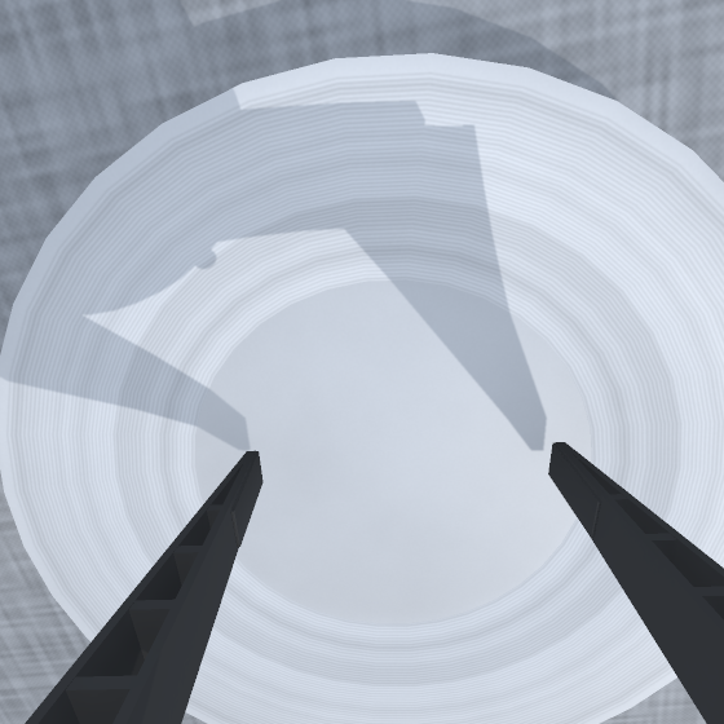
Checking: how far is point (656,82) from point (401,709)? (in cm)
Approx. 21 centimeters.

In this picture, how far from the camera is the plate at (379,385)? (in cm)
Approx. 12.8 centimeters.

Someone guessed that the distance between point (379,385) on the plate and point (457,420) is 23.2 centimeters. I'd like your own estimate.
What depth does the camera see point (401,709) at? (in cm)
Approx. 15.7 centimeters.

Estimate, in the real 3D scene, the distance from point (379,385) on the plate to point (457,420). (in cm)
Approx. 2.6 centimeters.

